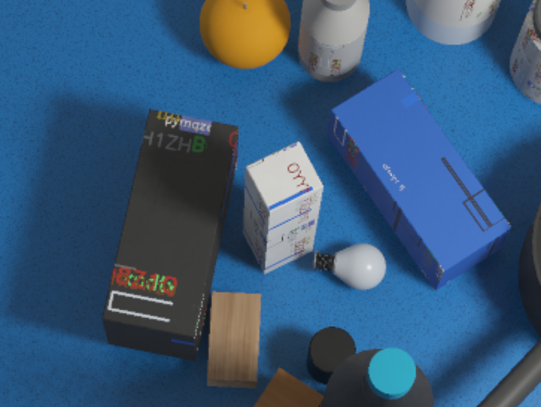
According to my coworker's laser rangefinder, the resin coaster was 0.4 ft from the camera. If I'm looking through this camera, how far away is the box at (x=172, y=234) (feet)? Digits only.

4.9

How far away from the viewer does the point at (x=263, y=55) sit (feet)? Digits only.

5.2

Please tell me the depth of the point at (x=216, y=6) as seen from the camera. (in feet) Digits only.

5.2

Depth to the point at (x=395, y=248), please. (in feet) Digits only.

5.3

